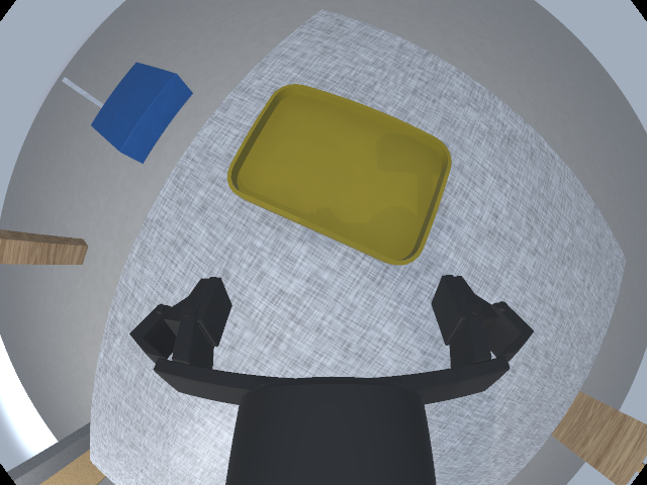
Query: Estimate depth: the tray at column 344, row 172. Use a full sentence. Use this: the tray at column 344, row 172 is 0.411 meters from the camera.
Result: The z-distance from the camera to the tray at column 344, row 172 is 0.411 meters.
